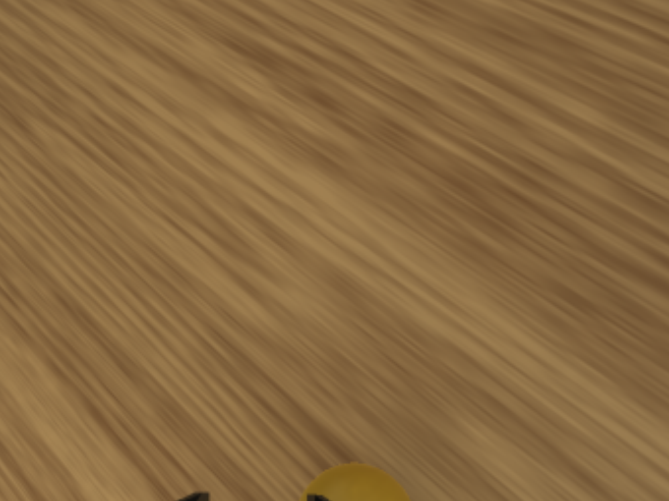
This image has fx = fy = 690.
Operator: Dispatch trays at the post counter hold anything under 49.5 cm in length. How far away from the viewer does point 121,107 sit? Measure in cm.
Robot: 25.9
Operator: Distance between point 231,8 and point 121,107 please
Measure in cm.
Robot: 5.6
